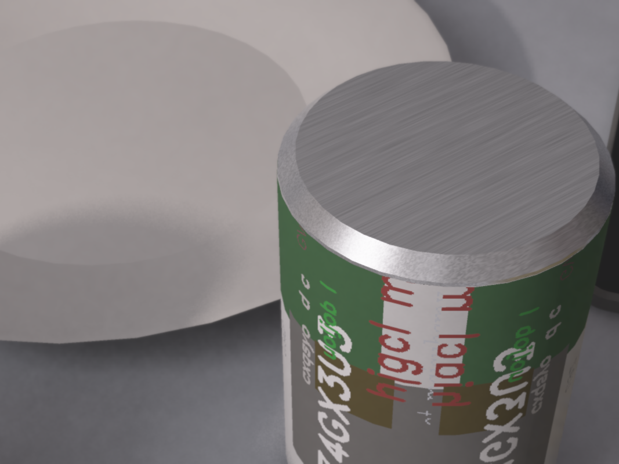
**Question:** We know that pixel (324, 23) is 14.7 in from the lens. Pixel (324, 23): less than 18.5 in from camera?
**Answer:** Yep

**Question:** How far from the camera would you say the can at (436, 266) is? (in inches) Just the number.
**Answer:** 7.5

